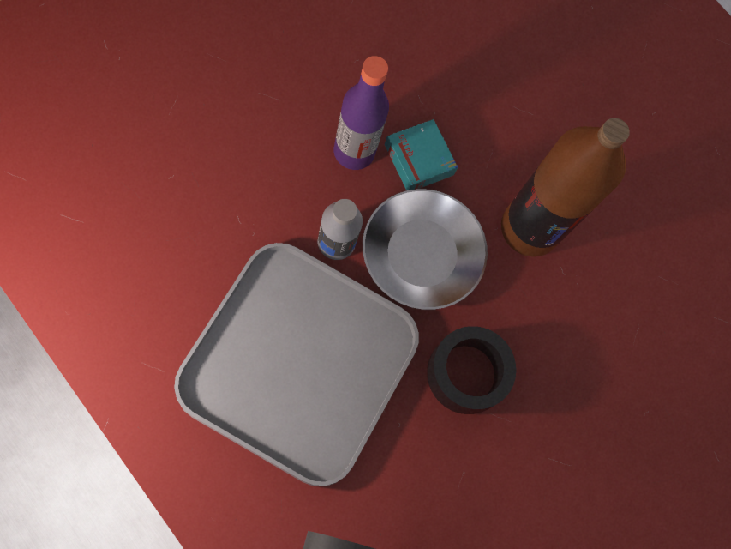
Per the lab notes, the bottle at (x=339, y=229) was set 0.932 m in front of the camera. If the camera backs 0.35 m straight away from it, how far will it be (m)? 1.282
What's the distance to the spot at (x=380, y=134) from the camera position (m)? 0.976
